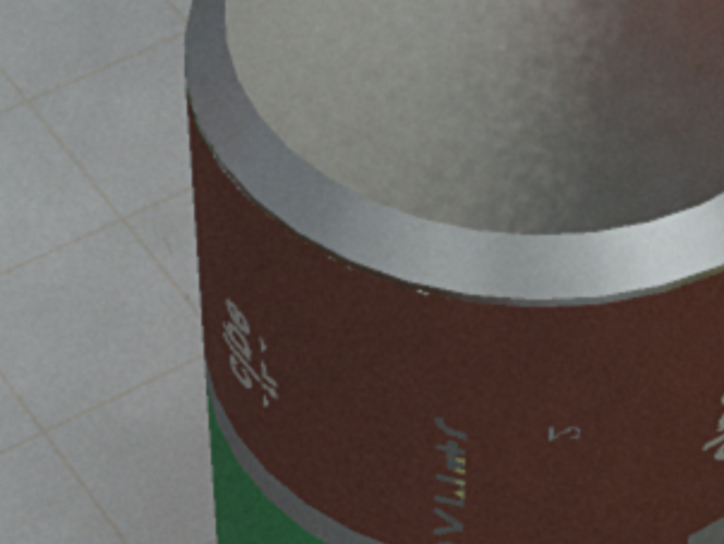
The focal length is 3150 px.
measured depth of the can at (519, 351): 28.3 cm
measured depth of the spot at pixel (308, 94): 29 cm
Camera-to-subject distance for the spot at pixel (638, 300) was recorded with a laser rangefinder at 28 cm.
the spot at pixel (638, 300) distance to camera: 28 cm
